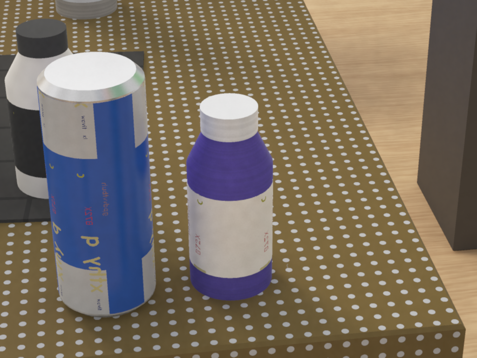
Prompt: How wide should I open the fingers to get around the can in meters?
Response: 0.052

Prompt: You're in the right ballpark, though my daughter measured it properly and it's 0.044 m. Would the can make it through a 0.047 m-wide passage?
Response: Yes.

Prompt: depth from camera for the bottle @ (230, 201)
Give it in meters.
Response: 0.494

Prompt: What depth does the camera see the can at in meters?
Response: 0.471

